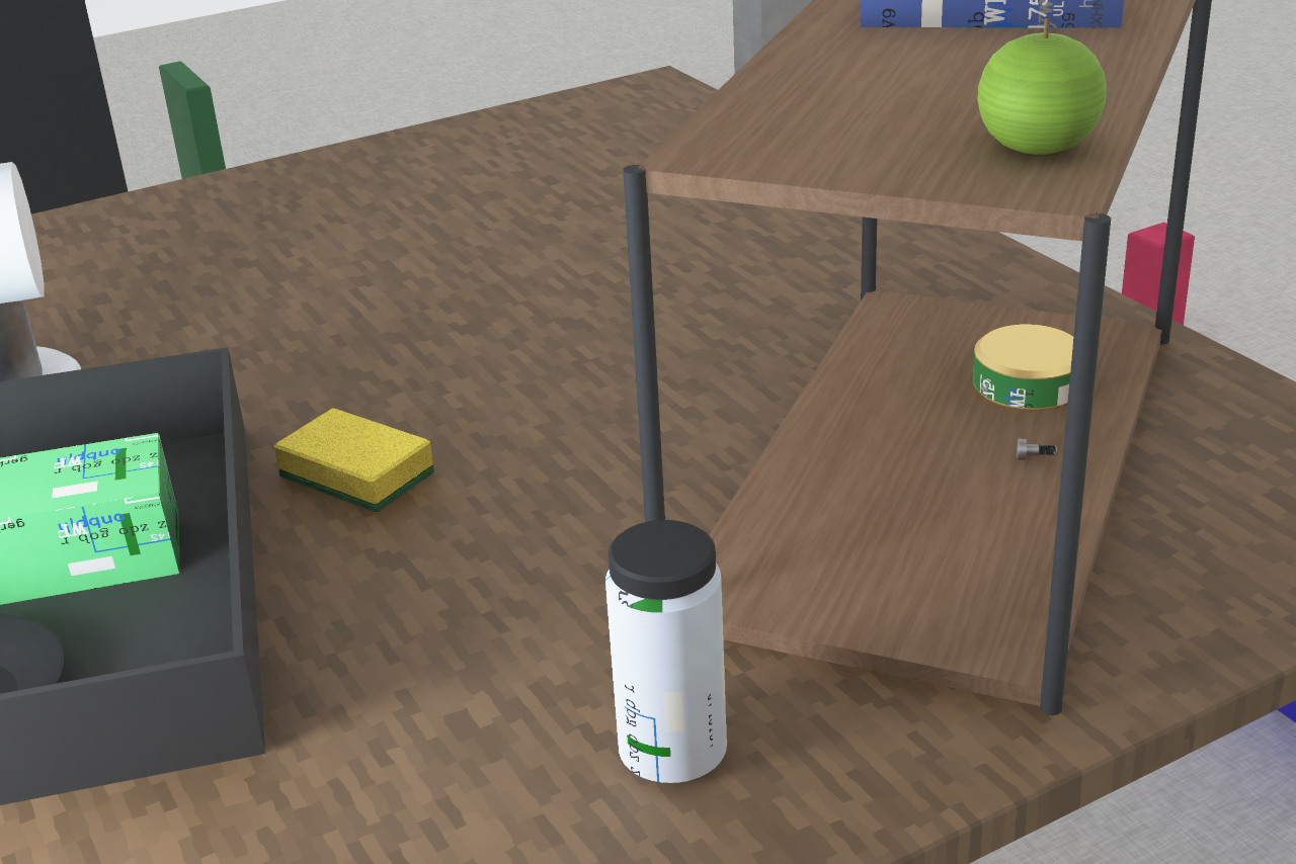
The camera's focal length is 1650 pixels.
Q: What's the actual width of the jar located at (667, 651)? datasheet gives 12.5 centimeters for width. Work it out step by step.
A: Actual span: about 12.5 cm, as given
Answer: 12.5 cm
